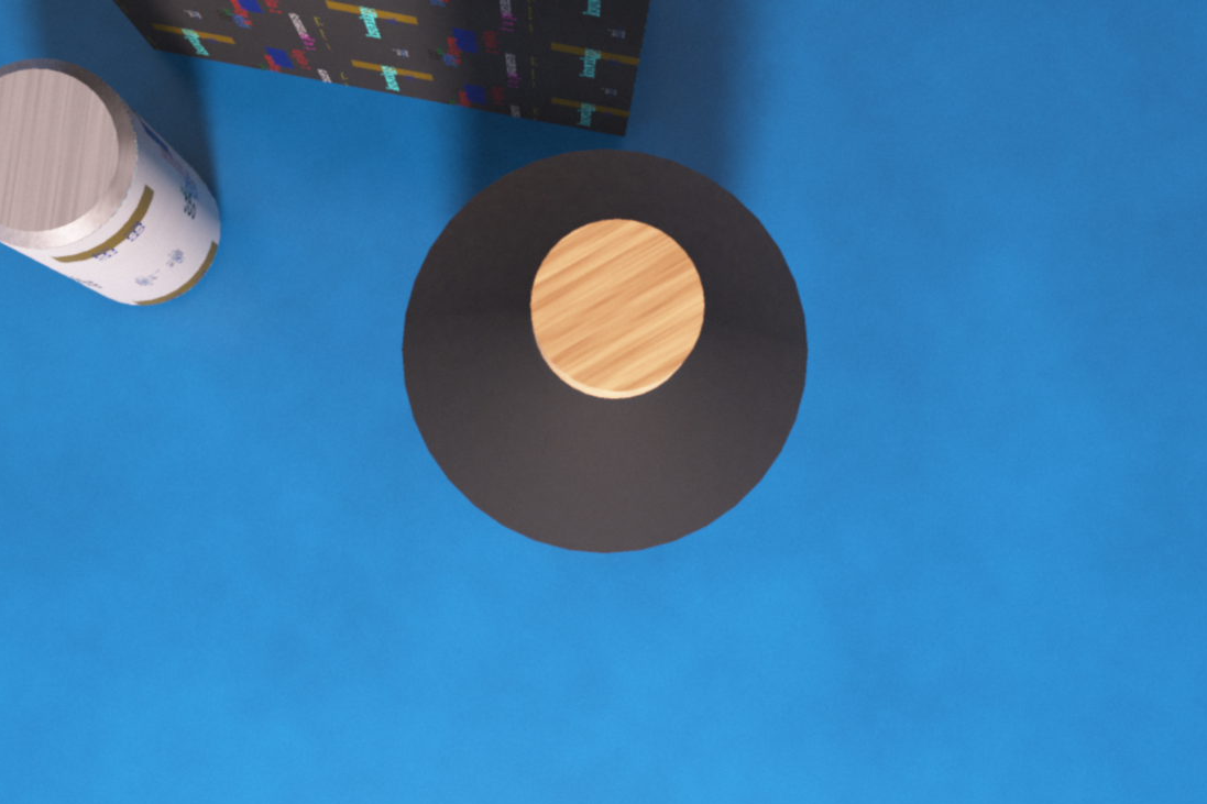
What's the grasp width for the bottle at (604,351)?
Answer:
0.086 meters.
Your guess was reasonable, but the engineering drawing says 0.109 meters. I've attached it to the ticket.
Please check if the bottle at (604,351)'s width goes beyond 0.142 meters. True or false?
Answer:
False.
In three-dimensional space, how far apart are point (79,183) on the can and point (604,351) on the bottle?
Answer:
0.295 meters.
